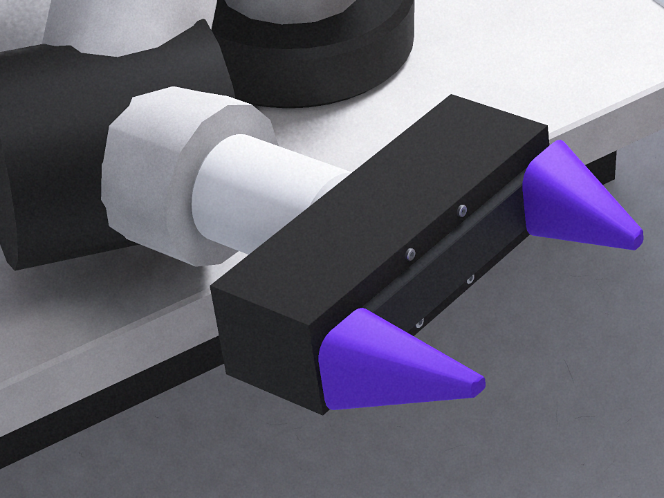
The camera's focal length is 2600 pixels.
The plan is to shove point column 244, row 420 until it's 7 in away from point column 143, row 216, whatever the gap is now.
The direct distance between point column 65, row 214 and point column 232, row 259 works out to 4 in.
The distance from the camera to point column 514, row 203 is 42 in.
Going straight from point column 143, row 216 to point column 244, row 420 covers 47 in.
